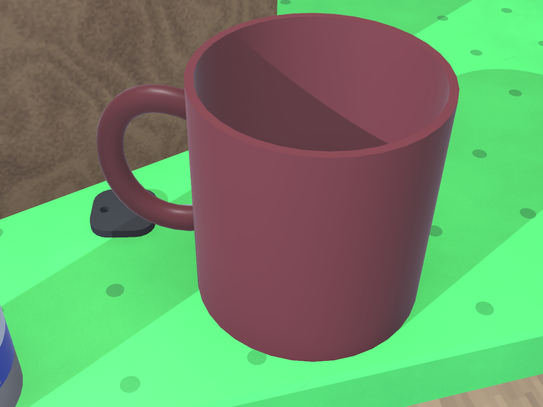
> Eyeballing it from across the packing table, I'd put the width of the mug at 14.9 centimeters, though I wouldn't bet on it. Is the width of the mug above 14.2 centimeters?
No
